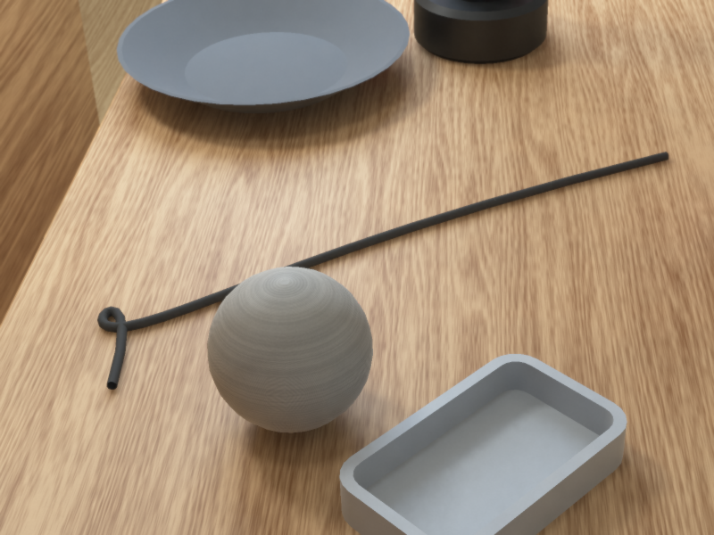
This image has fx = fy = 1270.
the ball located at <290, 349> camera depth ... 48.1cm
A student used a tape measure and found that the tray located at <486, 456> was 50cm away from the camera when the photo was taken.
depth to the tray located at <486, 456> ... 50cm
